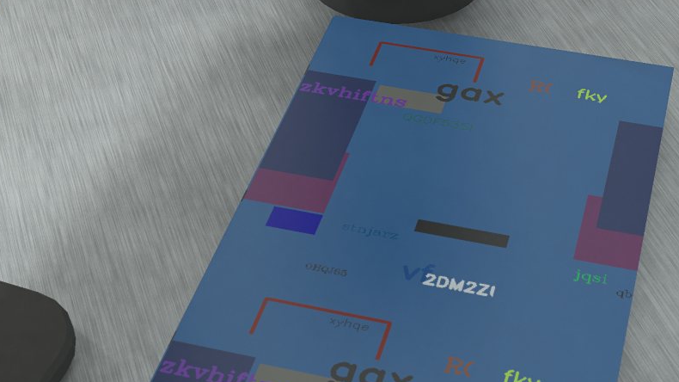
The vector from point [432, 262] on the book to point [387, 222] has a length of 2.7 cm.
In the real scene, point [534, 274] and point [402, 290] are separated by 4.8 cm, point to point.
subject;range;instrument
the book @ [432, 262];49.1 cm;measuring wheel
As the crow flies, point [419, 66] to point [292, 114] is 6.1 cm.
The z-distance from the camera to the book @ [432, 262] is 49.1 cm.
